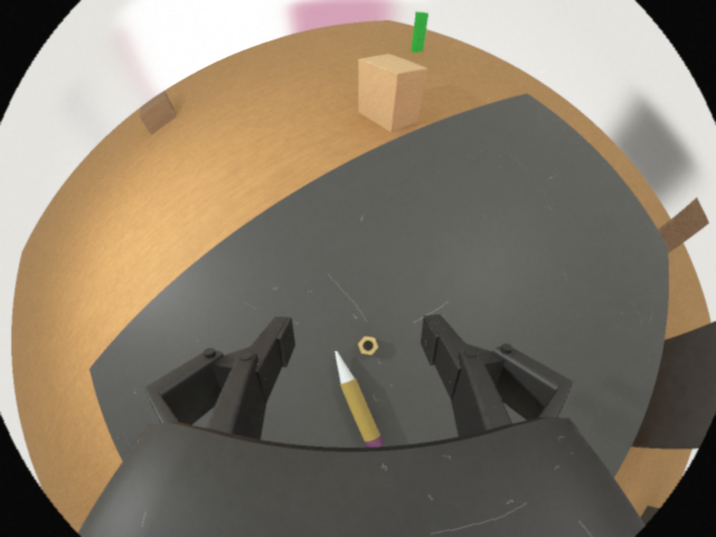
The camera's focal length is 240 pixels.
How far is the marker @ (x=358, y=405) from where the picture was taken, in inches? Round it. I'd say 7 in.
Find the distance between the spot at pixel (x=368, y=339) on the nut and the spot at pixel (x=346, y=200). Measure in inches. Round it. I'd say 7 in.
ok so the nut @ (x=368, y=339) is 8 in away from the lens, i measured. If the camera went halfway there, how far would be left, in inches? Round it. It works out to 4 in.
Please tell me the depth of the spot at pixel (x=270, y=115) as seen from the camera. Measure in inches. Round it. The camera is 52 in from the spot at pixel (x=270, y=115).
